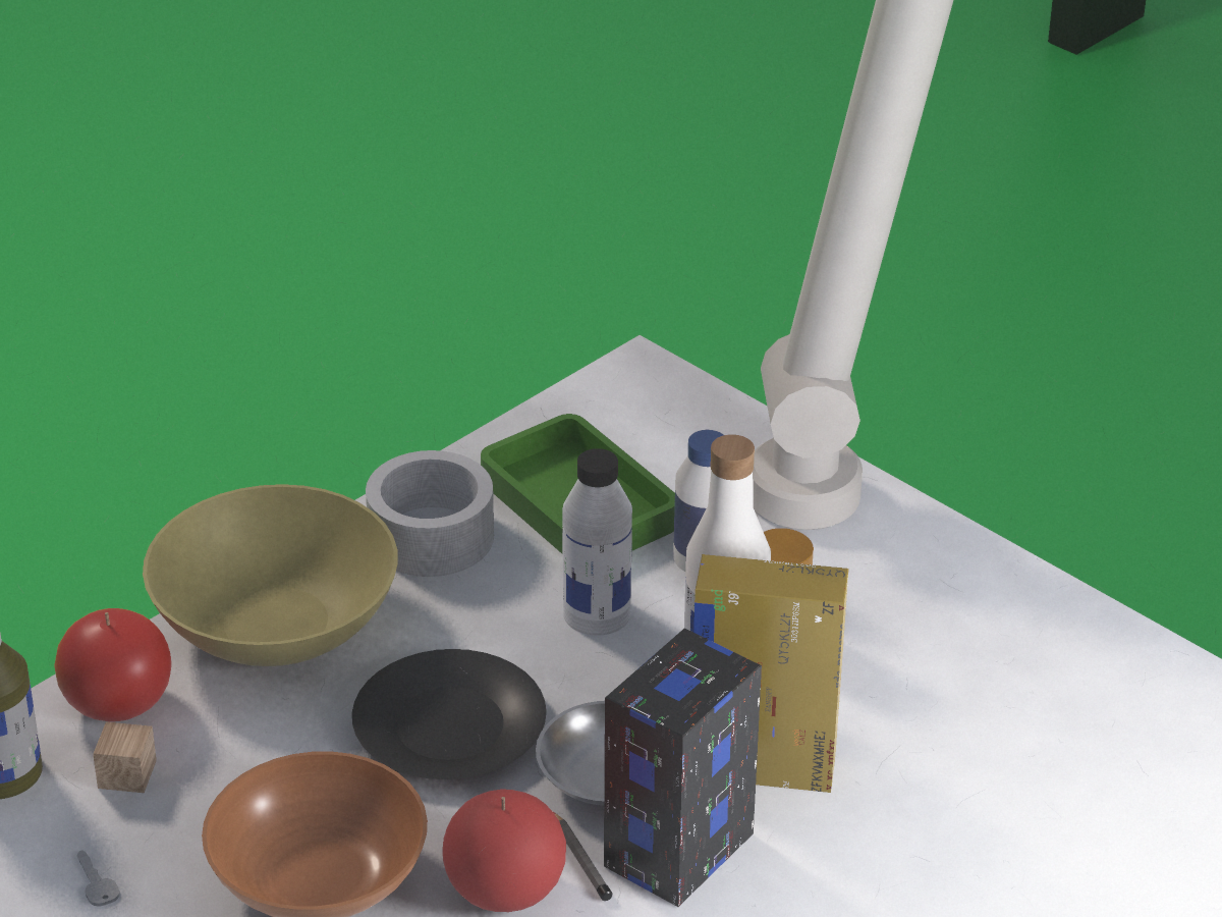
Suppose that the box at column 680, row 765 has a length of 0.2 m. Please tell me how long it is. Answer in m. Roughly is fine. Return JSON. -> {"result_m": 0.2}
